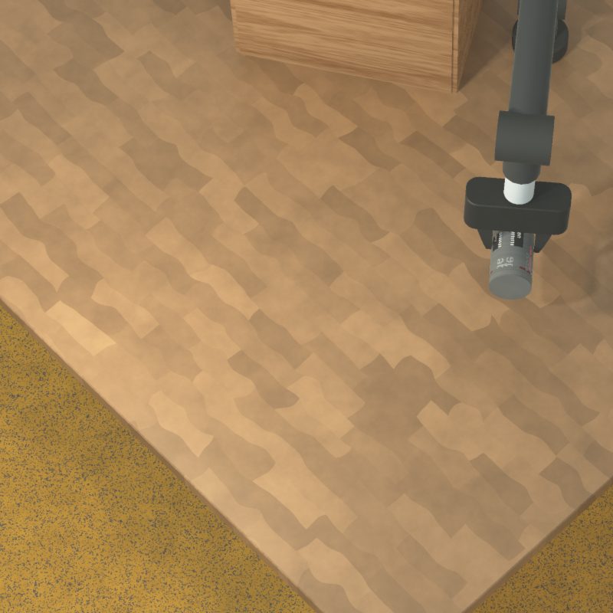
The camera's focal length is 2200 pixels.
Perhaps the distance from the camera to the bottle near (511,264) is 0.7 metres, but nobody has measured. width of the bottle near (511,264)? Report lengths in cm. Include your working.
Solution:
Distance ≈ 320.7 cm
Edges: (491, 264), (532, 266)
Apparent size = sqrt((532 - 491)^2 + (266 - 264)^2) = 41 px
True size = distance * apparent size / focal length = 320.7 * 41 / 2200 = 6.0 cm
